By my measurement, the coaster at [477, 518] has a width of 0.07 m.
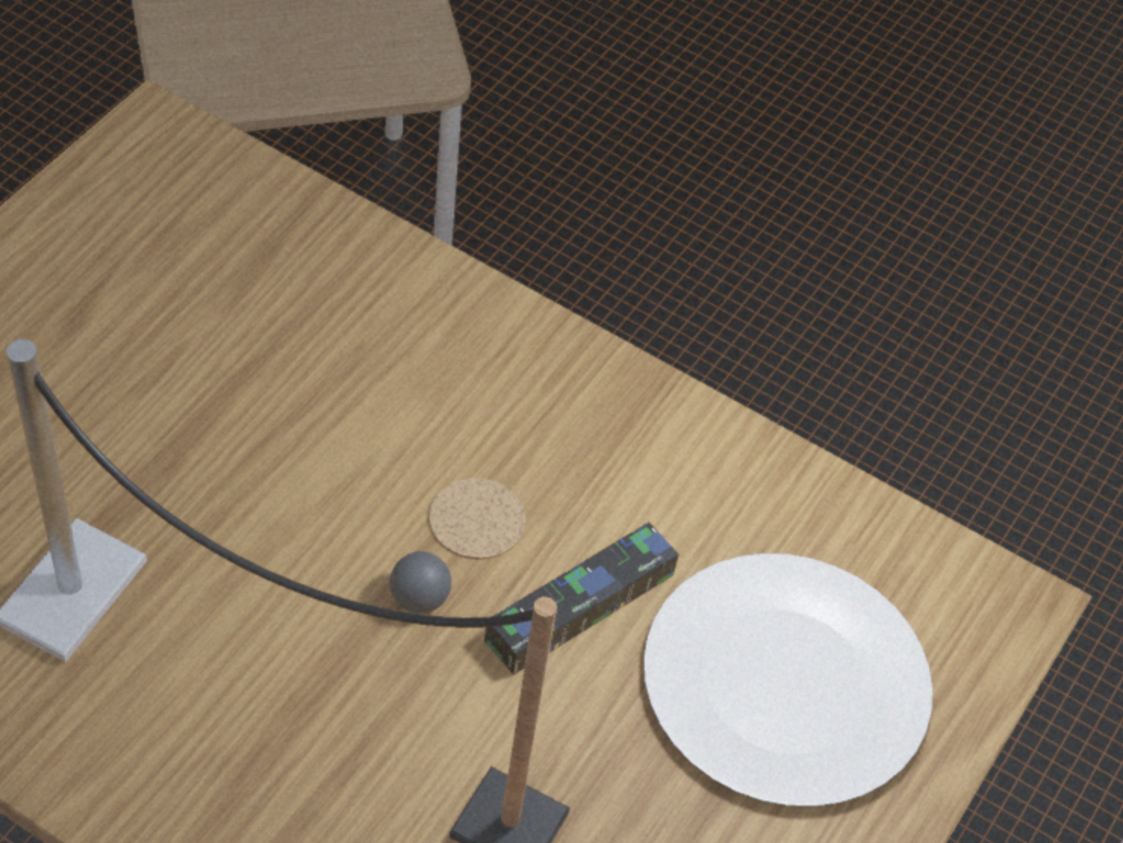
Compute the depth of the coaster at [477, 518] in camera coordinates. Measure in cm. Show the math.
Physical span ≈ 7.0 cm (from the question)
Opposite edges: (430, 519), (524, 519)
Apparent span = 524 − 430 = 94 px
Focal length ≈ 1960 px
Distance = focal length × physical span ÷ apparent span = 1960 × 7.0 ÷ 94 = 146.0 cm
